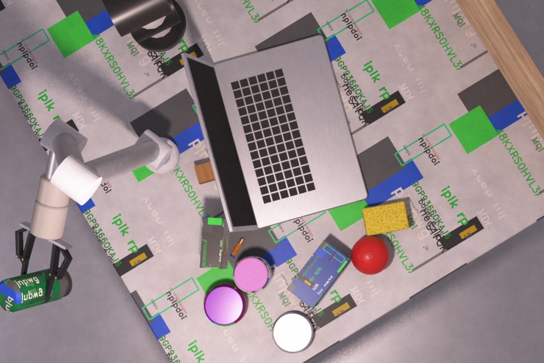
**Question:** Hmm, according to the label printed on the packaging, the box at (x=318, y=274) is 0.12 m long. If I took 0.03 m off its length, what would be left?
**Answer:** 0.09 m

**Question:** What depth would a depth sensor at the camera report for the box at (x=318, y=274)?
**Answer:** about 2.49 m

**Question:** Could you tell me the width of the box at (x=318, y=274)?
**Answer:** about 0.06 m

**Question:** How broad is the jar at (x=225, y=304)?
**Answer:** about 0.09 m

